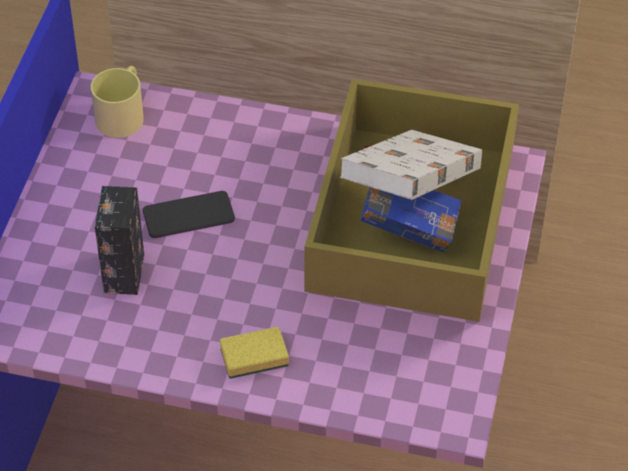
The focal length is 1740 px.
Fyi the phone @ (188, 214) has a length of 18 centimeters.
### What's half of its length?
9 centimeters

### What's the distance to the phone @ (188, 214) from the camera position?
363 centimeters

